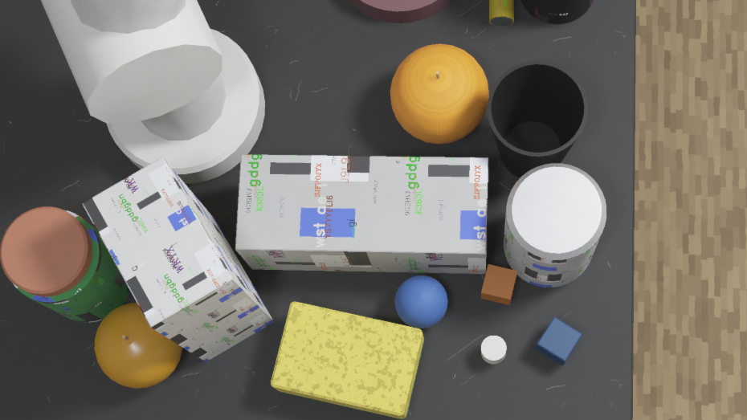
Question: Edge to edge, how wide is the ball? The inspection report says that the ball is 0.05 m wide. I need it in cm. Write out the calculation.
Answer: True size = 5.0 cm (from the question)
There's nothing to calculate: the width is 5.0 cm.
